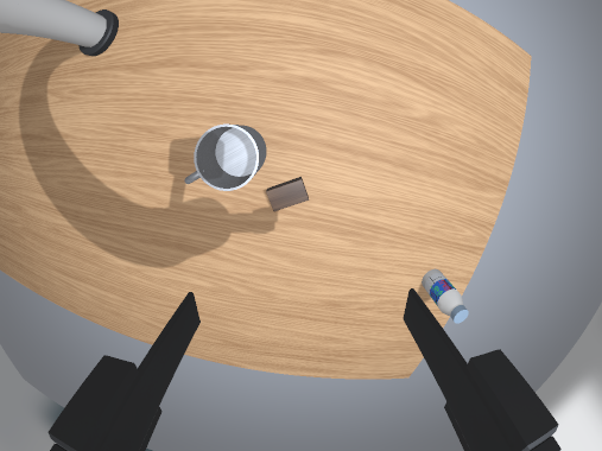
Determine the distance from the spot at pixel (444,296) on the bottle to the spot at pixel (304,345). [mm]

305

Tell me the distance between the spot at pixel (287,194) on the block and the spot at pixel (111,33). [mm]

425

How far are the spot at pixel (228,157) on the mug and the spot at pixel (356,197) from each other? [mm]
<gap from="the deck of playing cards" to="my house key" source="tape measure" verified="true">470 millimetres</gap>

207

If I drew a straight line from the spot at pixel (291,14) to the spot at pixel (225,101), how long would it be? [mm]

169

